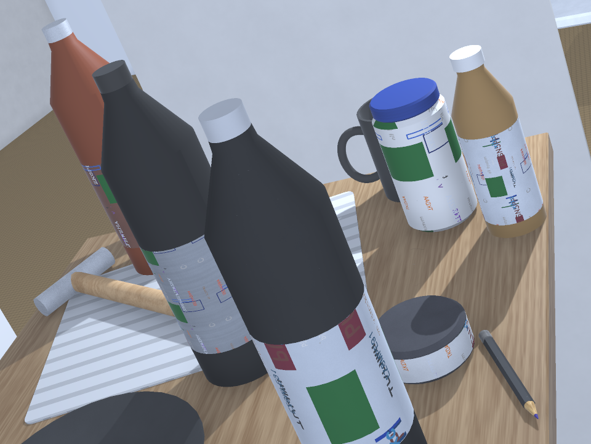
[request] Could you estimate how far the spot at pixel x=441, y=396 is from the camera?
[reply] 79.9 cm
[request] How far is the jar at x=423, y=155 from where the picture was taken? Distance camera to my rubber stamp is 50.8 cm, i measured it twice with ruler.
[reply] 97.8 cm
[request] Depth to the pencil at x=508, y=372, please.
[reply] 78 cm
